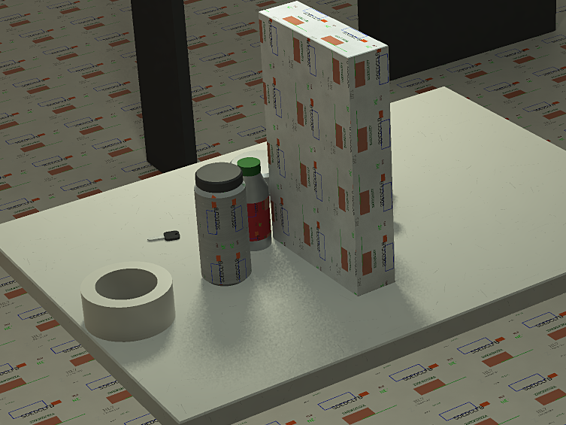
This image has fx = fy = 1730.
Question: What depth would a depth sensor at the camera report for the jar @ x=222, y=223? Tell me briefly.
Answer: Depth: 2.14 m.

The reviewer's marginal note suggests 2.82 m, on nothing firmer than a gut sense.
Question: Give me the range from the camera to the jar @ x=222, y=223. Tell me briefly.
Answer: It's 2.14 m away.

